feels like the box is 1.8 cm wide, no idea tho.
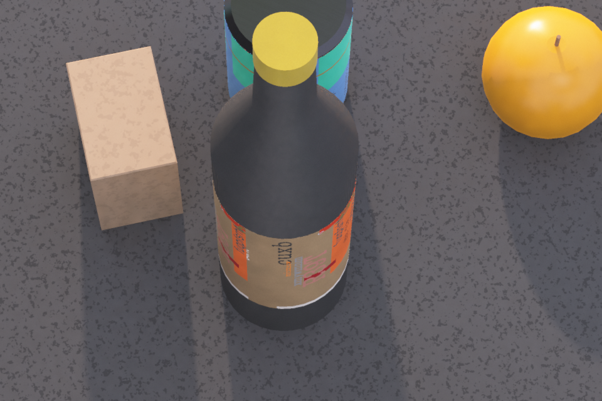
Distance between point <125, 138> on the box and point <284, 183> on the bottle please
Around 17.6 cm
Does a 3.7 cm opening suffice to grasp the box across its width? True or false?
False
